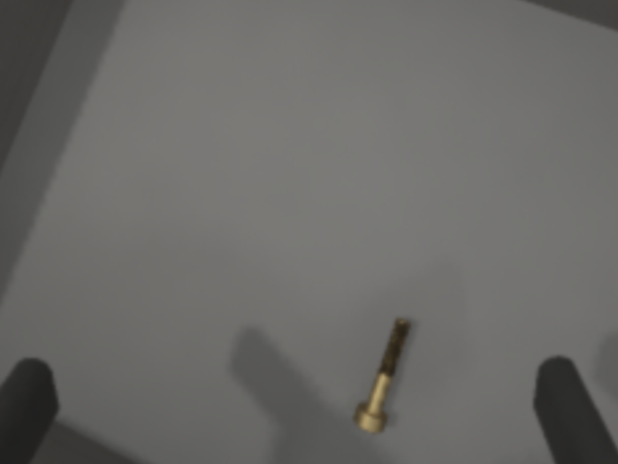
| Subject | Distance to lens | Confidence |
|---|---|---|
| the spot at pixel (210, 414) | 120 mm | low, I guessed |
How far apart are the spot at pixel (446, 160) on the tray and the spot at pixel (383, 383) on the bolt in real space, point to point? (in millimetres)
67 mm.
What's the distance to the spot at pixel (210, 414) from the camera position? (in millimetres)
204 mm.
